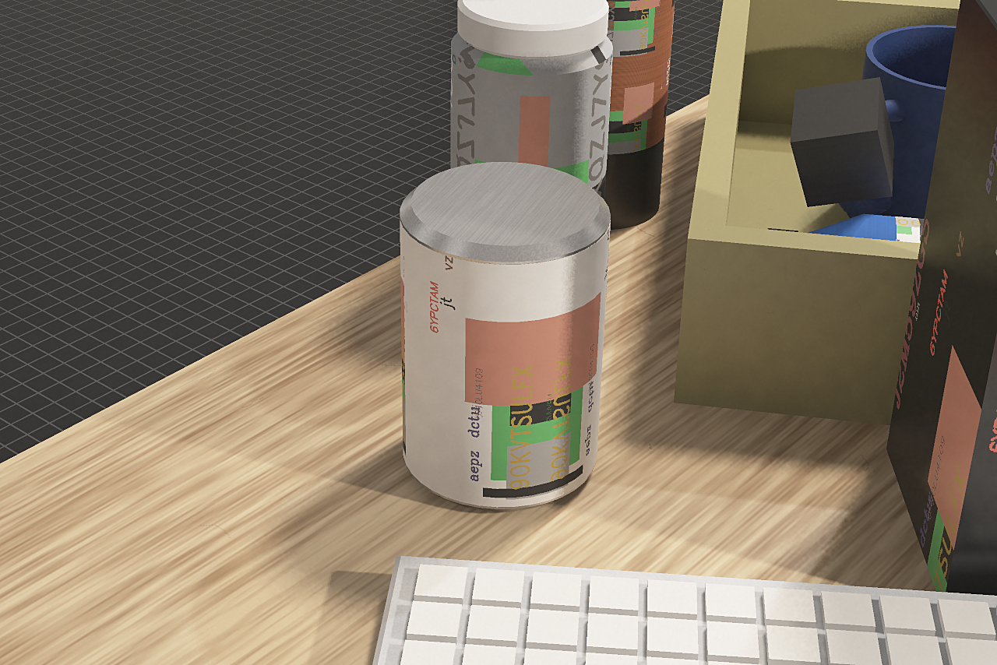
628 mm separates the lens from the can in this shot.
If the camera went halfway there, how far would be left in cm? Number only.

31.4

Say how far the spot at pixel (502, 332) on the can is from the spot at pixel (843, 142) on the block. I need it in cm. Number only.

23.3

